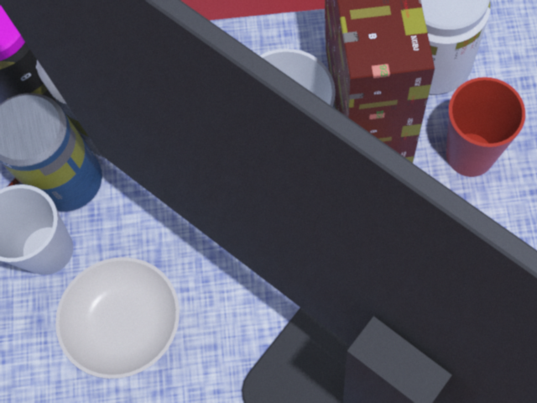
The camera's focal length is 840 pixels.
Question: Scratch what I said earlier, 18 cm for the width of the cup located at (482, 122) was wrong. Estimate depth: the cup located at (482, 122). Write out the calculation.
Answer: Actual size ≈ 6.5 cm
Opposite edges: (450, 101), (506, 147)
Apparent size = √((506 − 450)² + (147 − 101)²) = 72 px
Depth = focal length × actual size ÷ apparent size = 840 × 6.5 ÷ 72 = 75.8 cm
